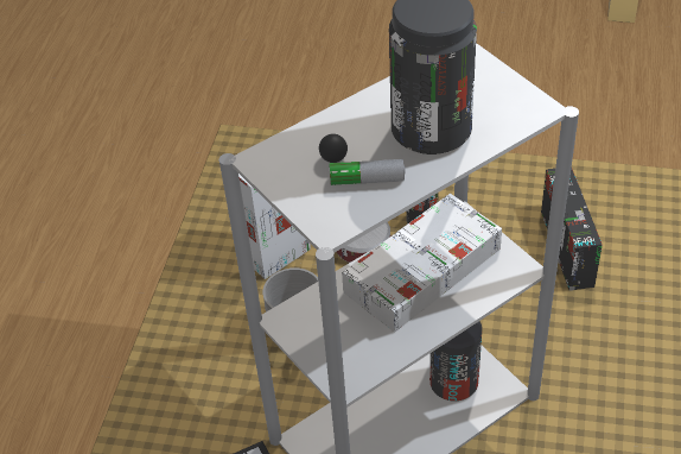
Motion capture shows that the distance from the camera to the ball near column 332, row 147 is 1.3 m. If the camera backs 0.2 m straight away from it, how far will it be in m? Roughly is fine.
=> 1.5
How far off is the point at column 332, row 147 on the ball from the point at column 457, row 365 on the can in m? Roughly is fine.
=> 0.55
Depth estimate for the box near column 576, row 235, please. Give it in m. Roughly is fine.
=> 1.89
